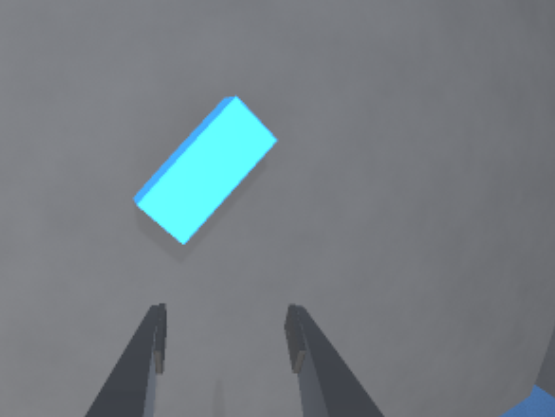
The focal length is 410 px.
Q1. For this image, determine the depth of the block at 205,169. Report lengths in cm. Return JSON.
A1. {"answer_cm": 22.7}

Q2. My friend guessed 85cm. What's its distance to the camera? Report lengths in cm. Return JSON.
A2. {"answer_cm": 22.7}

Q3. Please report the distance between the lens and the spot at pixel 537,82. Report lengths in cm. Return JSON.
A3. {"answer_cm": 39.2}

